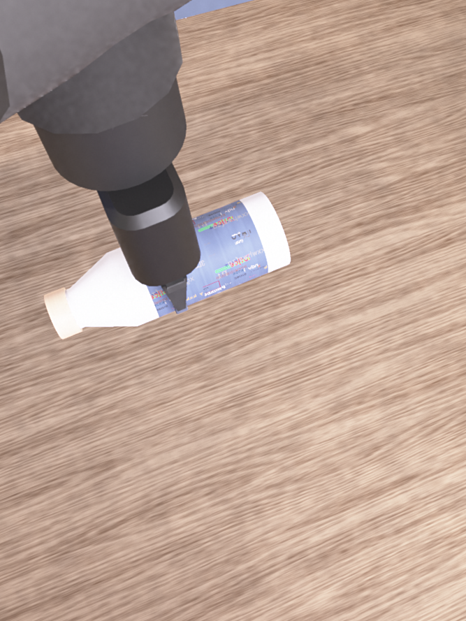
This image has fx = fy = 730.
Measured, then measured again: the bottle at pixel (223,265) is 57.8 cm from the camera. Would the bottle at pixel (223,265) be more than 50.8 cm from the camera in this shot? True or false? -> True
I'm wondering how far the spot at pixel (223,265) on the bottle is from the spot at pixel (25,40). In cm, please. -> 31.6 cm
